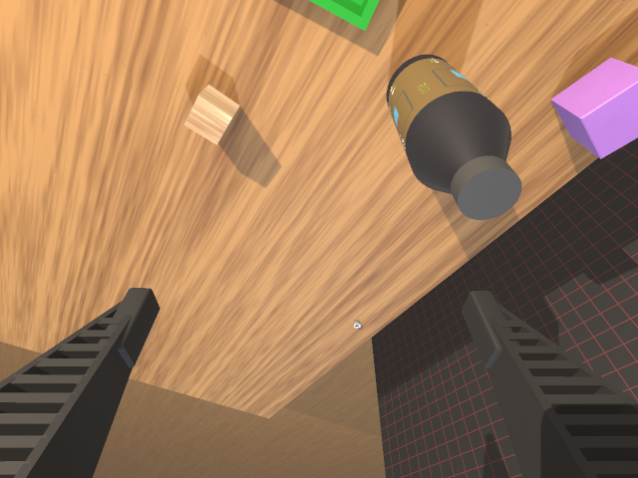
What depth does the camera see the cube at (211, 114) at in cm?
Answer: 29 cm
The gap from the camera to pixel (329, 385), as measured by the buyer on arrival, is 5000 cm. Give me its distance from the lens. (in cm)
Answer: It looks closer to 185 cm, so I'd double-check that 5000 cm.
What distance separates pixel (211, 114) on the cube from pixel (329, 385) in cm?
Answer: 181 cm
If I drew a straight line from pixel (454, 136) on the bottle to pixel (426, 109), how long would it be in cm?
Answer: 3 cm
